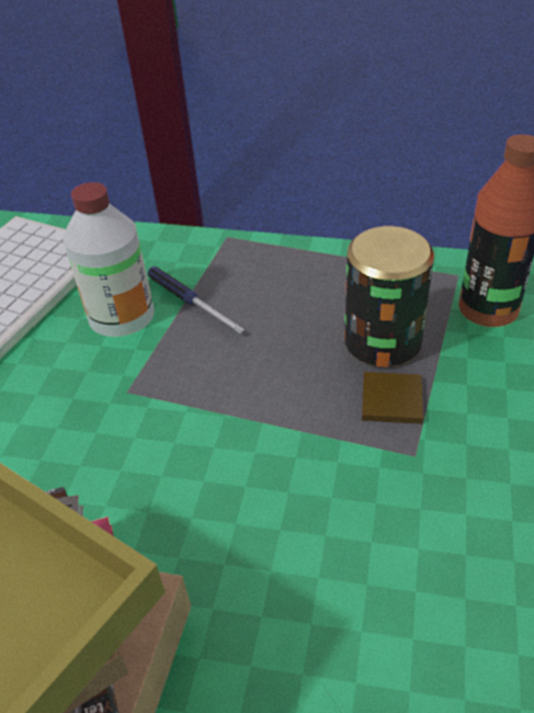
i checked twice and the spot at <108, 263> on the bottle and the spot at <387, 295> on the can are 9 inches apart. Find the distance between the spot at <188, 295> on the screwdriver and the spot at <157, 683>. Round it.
14 inches.

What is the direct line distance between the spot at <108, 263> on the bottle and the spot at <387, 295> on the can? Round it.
9 inches.

